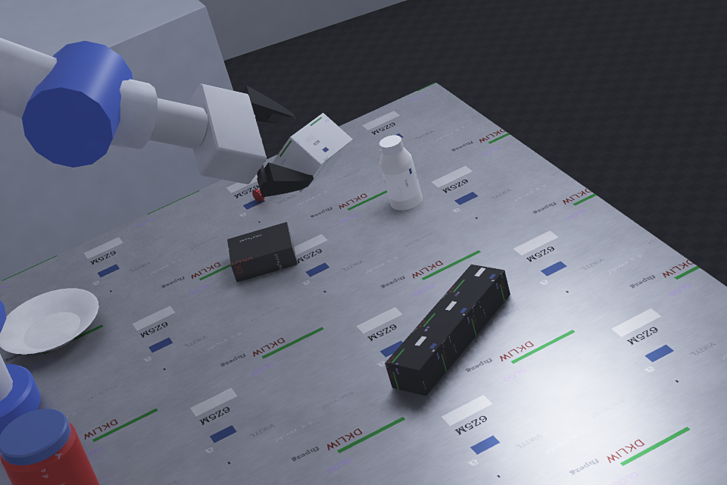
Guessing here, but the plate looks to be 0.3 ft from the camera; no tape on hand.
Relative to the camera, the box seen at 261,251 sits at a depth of 7 ft.
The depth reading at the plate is 7.1 ft.
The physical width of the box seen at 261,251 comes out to 0.3 ft.
